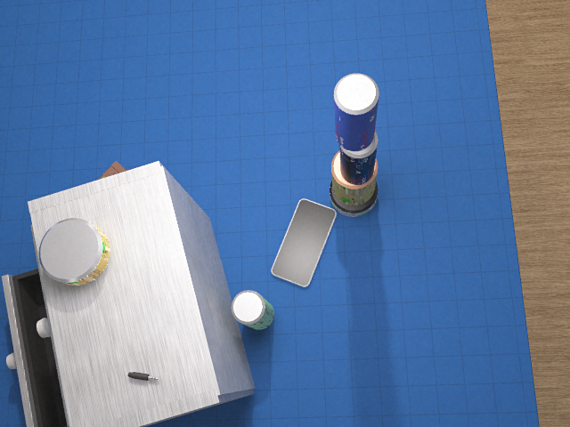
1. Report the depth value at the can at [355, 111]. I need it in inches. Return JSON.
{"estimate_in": 28.4}
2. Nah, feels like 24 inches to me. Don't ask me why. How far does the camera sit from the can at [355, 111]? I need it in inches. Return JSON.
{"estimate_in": 28.4}
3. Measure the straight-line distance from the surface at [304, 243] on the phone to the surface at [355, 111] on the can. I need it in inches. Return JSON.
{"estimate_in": 16.5}
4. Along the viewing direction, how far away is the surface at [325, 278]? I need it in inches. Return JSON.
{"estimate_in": 42.9}
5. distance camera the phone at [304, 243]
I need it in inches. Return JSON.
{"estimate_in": 43.3}
